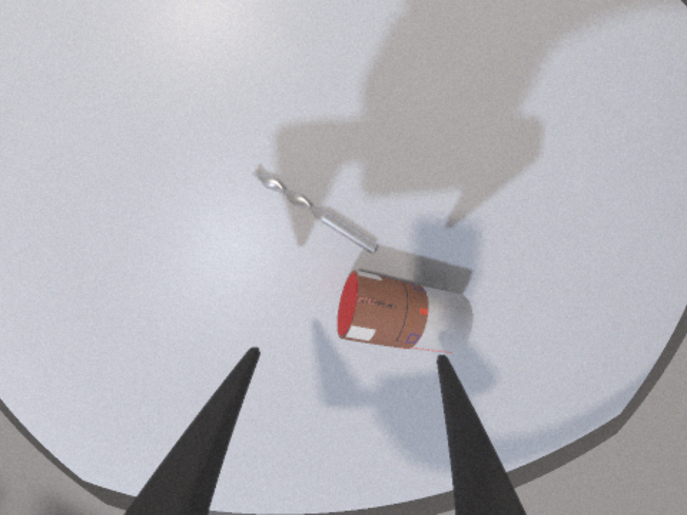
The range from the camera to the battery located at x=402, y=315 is 5 inches.
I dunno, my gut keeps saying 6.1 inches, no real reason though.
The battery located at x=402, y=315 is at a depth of 5 inches.
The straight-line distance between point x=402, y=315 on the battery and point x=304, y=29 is 5.1 inches.
